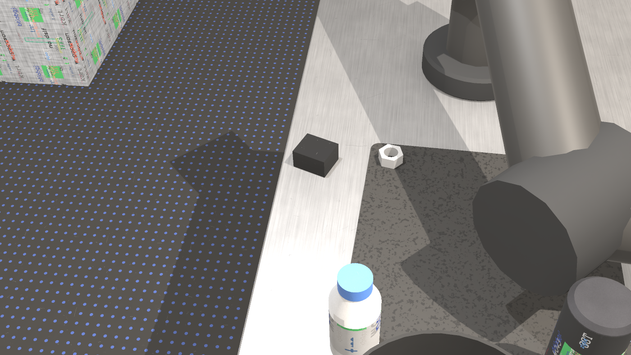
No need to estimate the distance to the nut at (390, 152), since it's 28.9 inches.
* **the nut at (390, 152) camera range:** 28.9 inches
